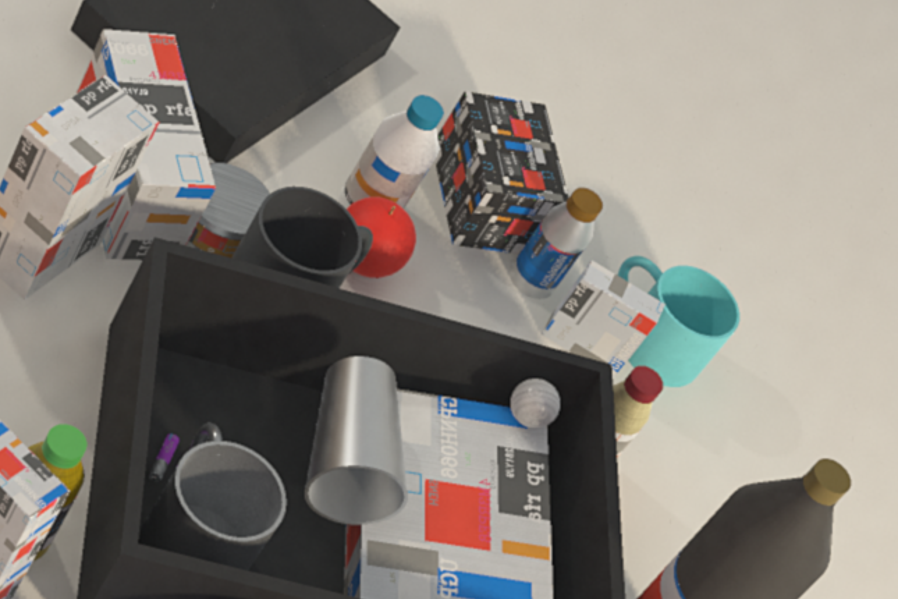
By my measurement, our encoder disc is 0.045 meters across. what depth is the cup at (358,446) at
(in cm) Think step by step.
Actual size ≈ 6.6 cm
Edges: (315, 440), (401, 440)
Apparent size = 401 - 315 = 86 px
Focal length ≈ 2380 px
Depth = focal length · actual size / apparent size = 2380 · 6.6 / 86 = 182.7 cm
